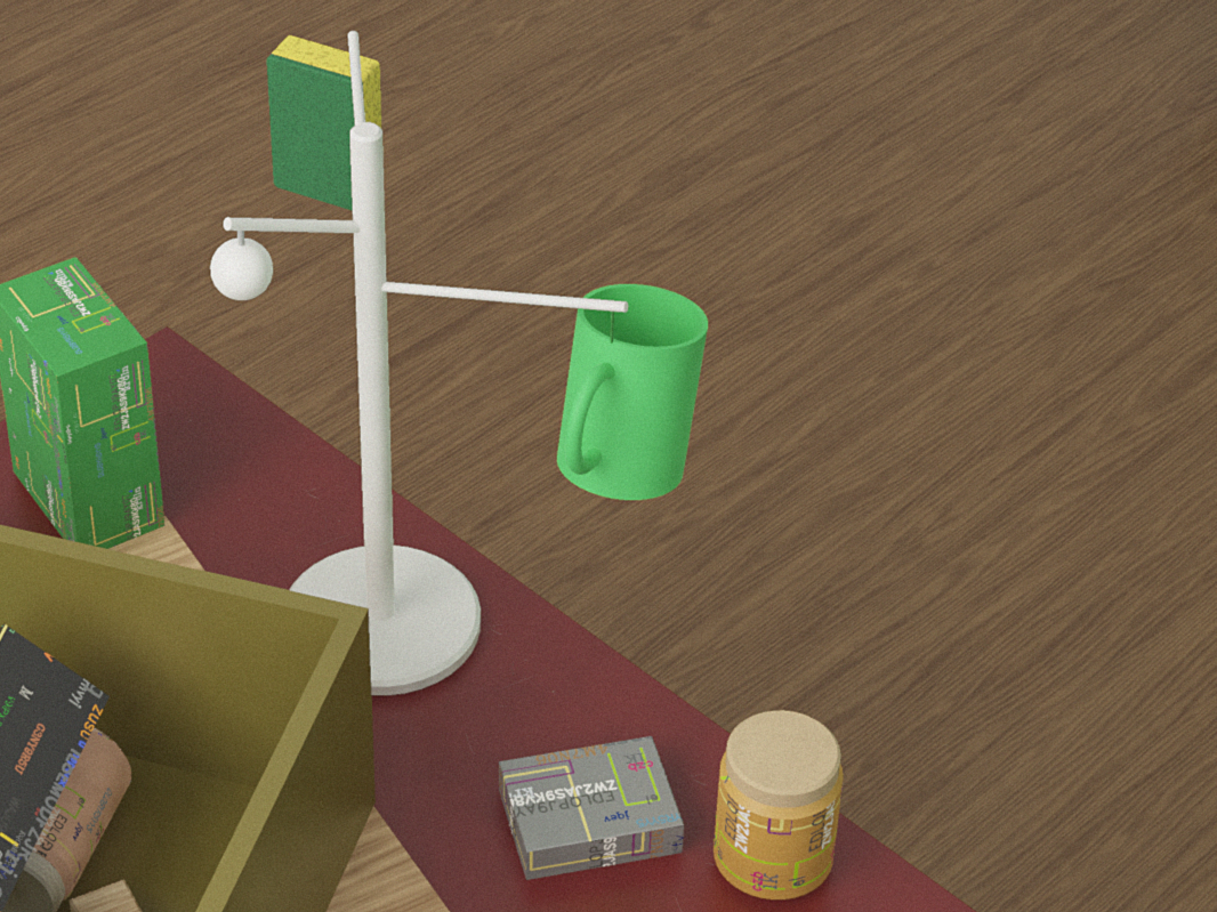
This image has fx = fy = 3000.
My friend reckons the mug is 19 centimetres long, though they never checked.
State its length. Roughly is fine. 13 centimetres.
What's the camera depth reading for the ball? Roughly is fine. 169 centimetres.
